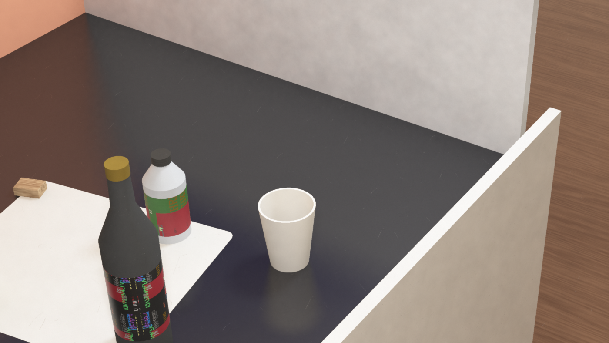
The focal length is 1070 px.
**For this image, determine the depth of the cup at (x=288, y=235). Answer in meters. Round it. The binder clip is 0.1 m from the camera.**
approximately 1.5 m

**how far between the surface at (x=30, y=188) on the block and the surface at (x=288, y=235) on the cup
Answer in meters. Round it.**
approximately 0.5 m

